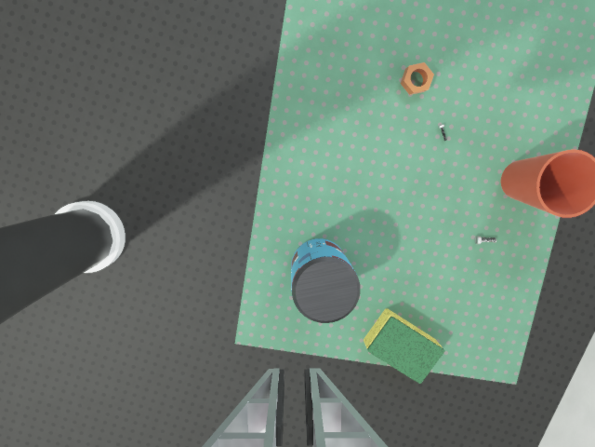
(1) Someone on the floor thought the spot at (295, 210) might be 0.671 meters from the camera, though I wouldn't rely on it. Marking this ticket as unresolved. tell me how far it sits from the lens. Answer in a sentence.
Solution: I'd estimate 0.53 meters.
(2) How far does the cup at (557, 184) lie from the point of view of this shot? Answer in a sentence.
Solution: It's 0.497 meters away.
